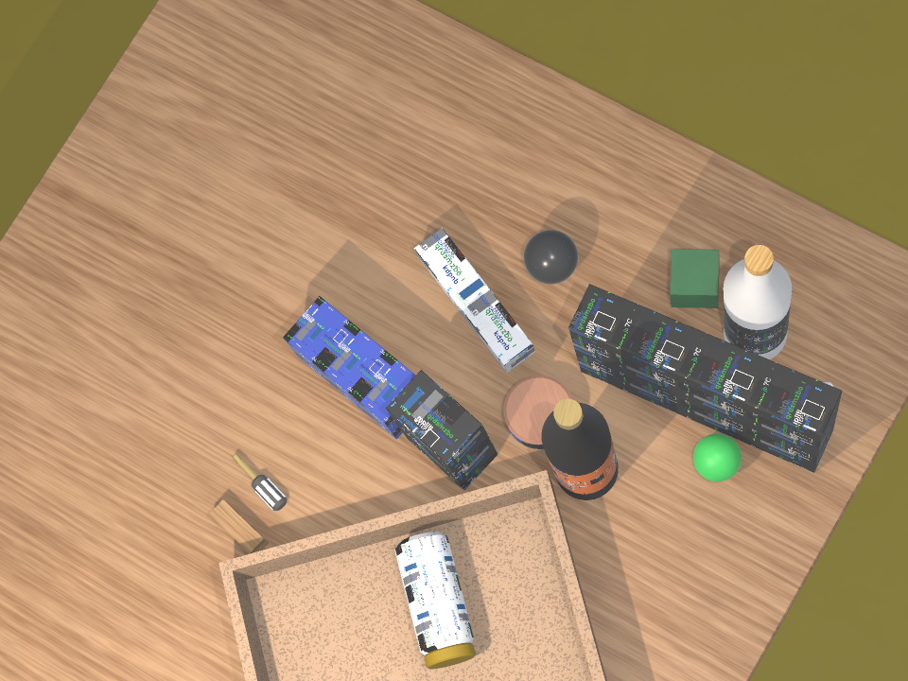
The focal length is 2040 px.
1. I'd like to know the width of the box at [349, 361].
In reality, the box at [349, 361] is 0.07 m wide.
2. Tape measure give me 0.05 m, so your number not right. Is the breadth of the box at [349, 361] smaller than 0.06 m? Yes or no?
yes
